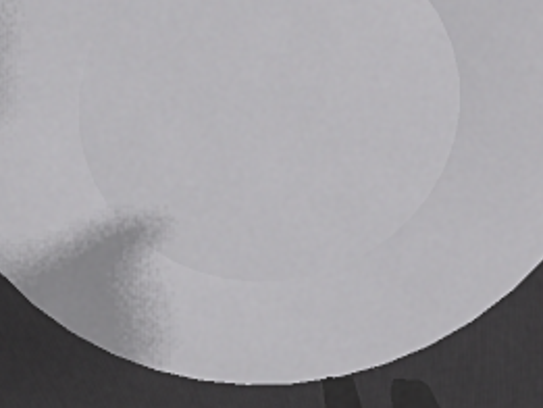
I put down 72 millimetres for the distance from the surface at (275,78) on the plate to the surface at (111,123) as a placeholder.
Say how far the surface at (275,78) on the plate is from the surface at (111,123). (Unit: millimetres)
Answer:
I get 63 millimetres.
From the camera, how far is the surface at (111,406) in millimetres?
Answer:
Estimated at 293 millimetres.
